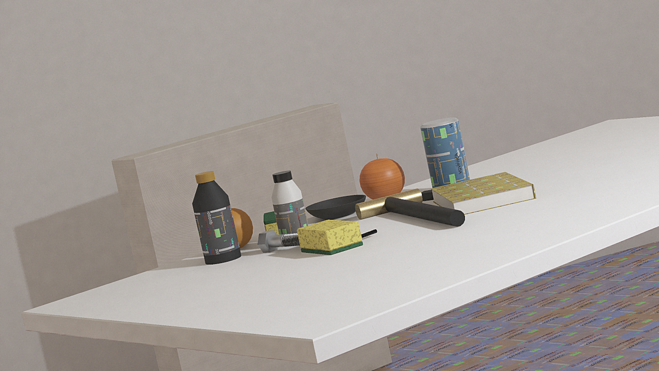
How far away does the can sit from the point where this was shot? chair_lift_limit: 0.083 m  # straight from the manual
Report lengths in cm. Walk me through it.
Physical span ≈ 11.1 cm
Opposite edges: (438, 119), (451, 184)
Span in the image = √((451 - 438)² + (184 - 119)²) = 66 px
Focal length ≈ 1540 px
Distance = focal length × physical span / span in the image = 1540 × 11.1 / 66 = 259.0 cm
